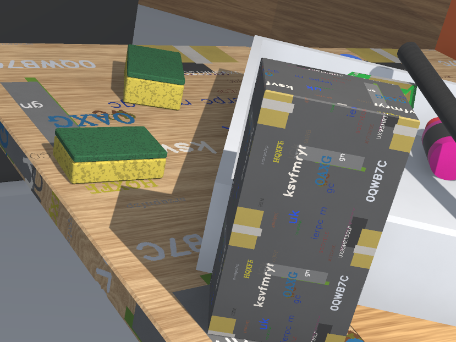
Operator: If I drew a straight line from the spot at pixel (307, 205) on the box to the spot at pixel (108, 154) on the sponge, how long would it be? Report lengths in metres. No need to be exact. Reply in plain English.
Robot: 0.24 meters
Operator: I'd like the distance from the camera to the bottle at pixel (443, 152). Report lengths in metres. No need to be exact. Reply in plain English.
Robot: 0.78 meters.
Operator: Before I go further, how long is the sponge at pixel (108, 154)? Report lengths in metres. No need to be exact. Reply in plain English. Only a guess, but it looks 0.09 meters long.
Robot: My estimate is 0.1 meters.
